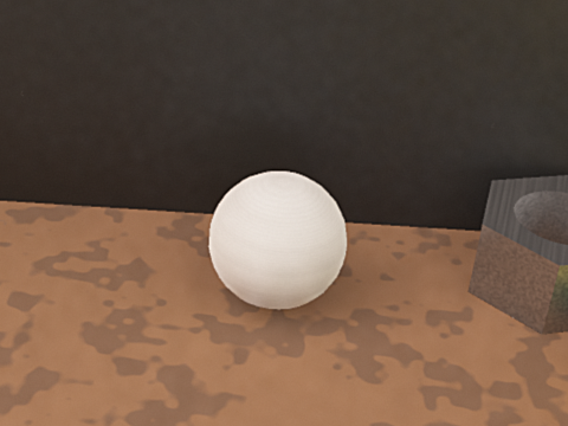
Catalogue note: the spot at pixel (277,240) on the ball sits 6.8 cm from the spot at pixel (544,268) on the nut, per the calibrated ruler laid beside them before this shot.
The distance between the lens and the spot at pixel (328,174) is 34.1 cm.
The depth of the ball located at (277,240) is 29 cm.
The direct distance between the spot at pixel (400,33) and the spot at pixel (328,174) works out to 4.5 cm.
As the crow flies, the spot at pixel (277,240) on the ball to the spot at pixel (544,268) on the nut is 6.8 cm.
